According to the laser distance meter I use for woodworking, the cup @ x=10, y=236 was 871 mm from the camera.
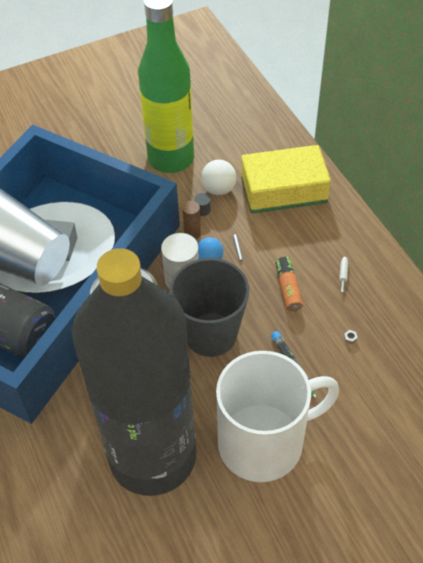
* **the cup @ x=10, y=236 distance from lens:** 871 mm
